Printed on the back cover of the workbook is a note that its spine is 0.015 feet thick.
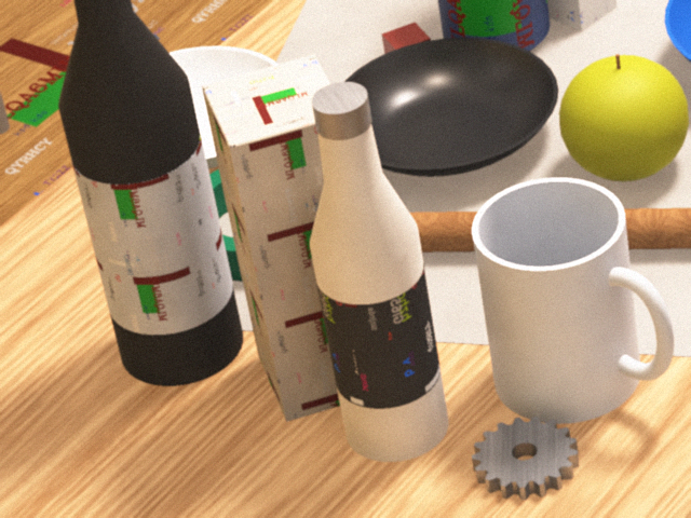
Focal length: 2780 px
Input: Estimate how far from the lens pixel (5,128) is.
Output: about 10.5 feet
